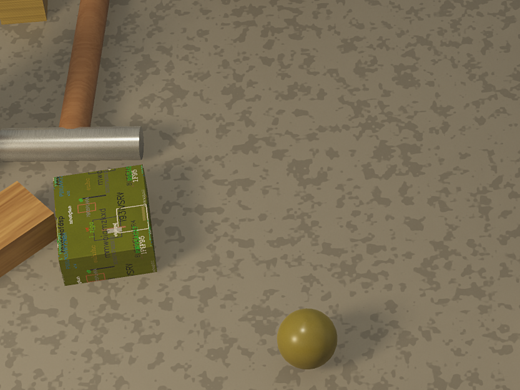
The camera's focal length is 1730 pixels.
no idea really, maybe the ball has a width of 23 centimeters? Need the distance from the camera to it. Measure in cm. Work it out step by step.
Actual span ≈ 4.2 cm
Edge pixels: (285, 317), (328, 359)
Span in pixels = √((328 − 285)² + (359 − 317)²) = 60 px
Depth = focal length × actual span ÷ span in pixels = 1730 × 4.2 ÷ 60 = 121.1 cm
